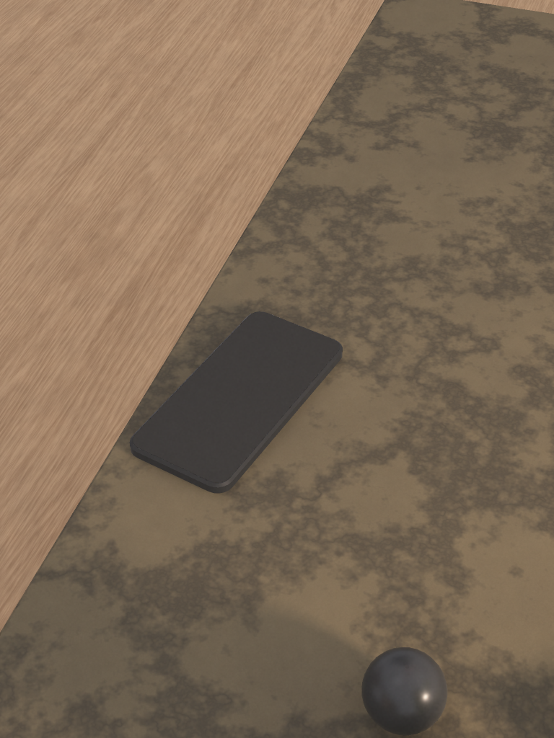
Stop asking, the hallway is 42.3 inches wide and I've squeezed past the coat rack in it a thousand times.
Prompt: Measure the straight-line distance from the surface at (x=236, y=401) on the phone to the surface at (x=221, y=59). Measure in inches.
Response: 87.2 inches

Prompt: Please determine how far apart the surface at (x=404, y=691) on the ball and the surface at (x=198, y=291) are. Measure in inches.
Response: 67 inches

